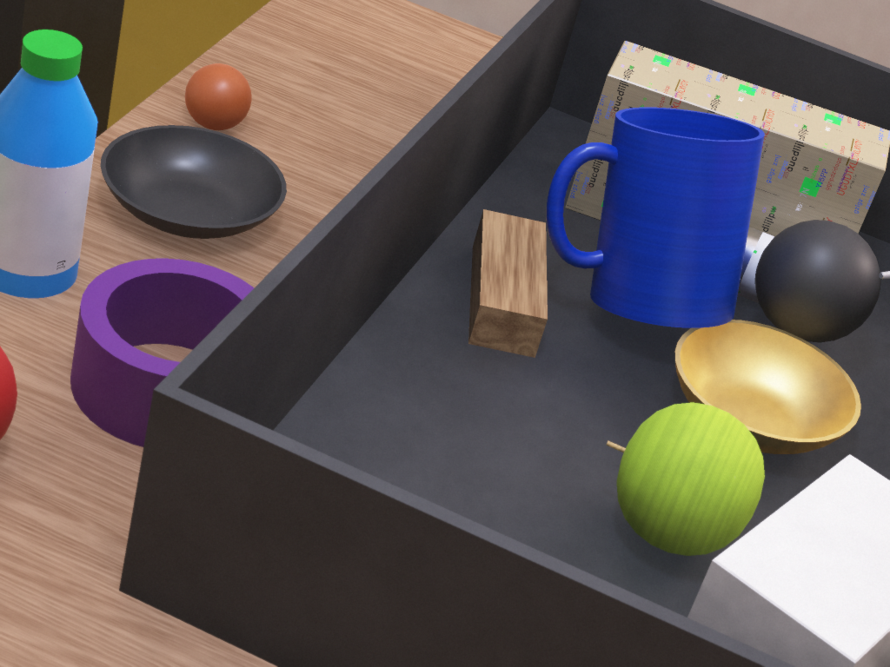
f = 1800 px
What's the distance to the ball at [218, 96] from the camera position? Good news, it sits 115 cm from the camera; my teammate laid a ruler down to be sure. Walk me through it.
Distance ≈ 115.0 cm (given)
There's nothing to calculate: the depth is 115.0 cm.
